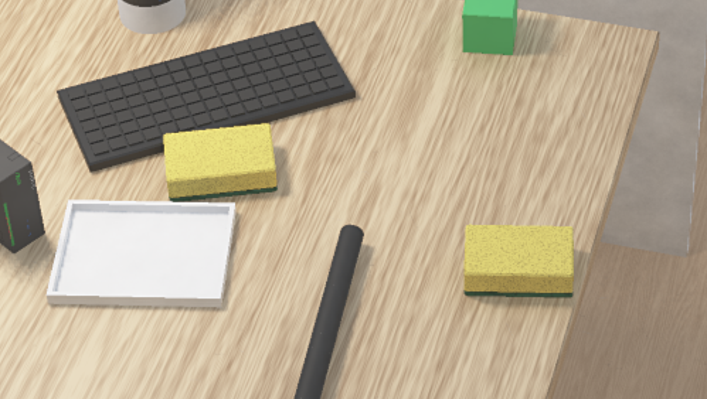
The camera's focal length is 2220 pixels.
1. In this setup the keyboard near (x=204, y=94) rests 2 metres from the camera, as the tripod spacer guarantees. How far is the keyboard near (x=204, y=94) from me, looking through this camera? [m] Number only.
2
